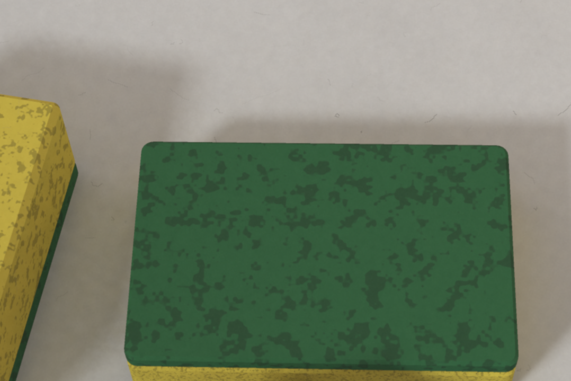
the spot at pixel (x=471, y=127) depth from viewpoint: 48.1 cm.
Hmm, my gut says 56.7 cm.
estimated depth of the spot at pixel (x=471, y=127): 48.1 cm.
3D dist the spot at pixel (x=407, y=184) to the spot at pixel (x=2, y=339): 12.5 cm.
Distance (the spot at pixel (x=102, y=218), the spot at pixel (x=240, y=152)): 5.1 cm.
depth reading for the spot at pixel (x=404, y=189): 44.3 cm.
